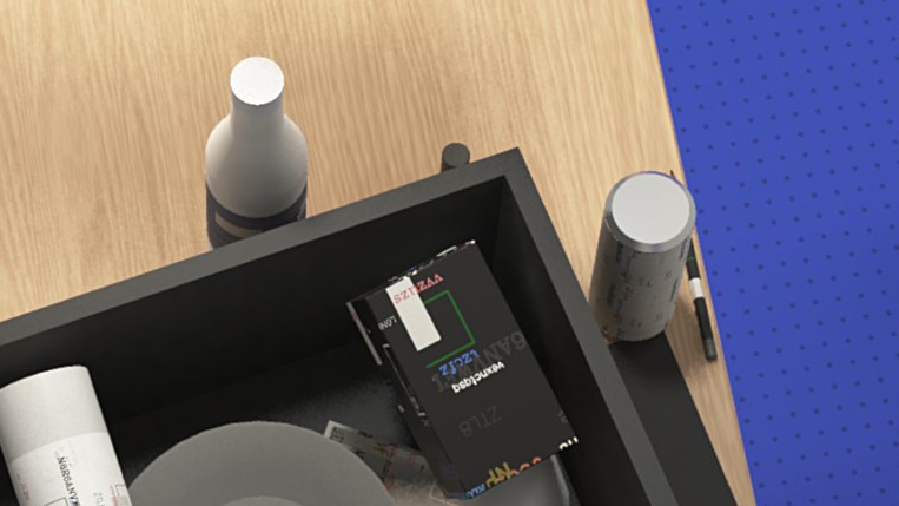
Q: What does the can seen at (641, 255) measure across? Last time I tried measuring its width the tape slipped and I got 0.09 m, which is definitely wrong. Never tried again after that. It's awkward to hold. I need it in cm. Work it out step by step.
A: Distance from the camera ≈ 246.0 cm
Edges: (598, 248), (685, 263)
Apparent span = √((685 − 598)² + (263 − 248)²) = 88 px
Focal length ≈ 4200 px
True span = distance from the camera × apparent span / focal length = 246.0 × 88 / 4200 = 5.2 cm
